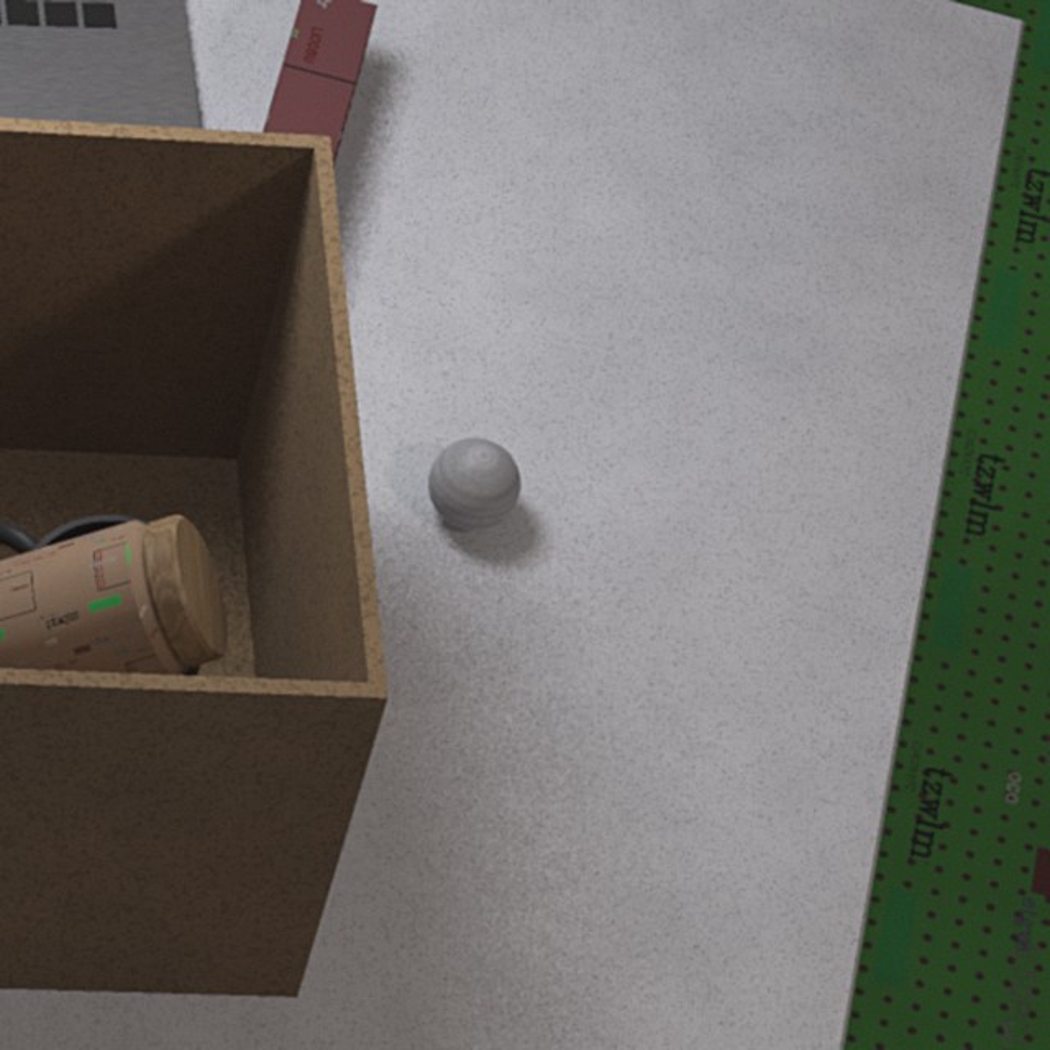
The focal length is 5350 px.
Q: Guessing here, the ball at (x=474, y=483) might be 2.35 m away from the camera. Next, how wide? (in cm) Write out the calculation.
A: Depth ≈ 245.2 cm
Edge pixels: (429, 483), (519, 483)
Size in pixels = 519 - 429 = 90 px
Physical size = depth × size in pixels / focal length = 245.2 × 90 / 5350 = 4.1 cm
